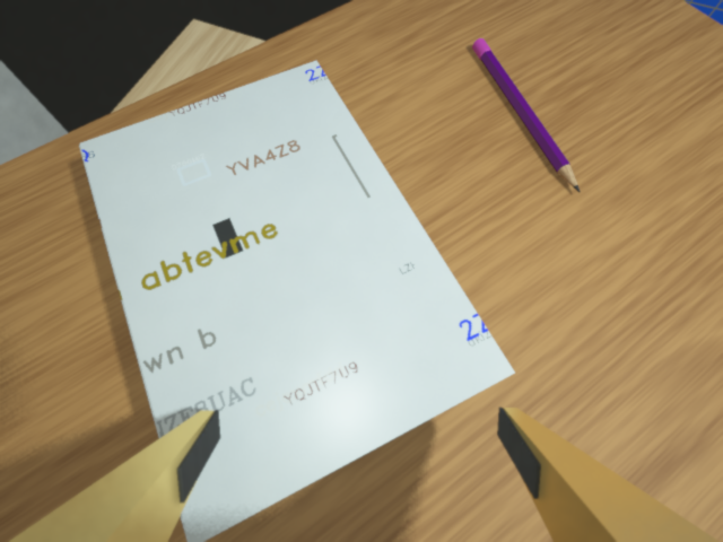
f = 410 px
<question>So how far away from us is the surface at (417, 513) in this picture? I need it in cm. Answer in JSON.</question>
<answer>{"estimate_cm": 17.3}</answer>
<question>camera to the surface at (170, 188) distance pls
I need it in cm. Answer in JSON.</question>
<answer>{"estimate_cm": 20.6}</answer>
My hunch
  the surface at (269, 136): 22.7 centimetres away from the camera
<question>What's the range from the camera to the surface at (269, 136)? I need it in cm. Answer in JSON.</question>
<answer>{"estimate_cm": 21.9}</answer>
